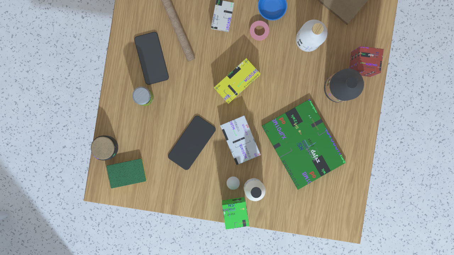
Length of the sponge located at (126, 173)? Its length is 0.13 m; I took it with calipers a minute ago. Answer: 0.13 m.
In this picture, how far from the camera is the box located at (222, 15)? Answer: 3.47 m.
